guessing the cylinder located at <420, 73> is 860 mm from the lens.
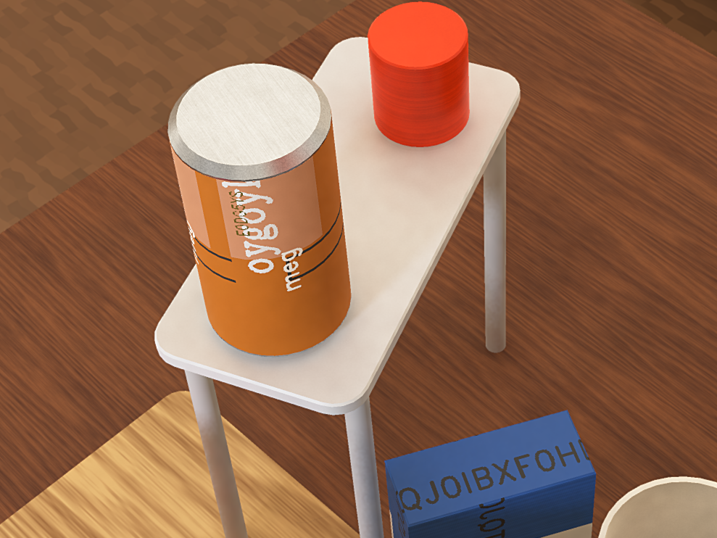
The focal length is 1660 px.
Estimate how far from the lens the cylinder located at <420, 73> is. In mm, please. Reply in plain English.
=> About 779 mm from the camera.
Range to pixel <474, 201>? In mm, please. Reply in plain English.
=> 1066 mm from the camera.
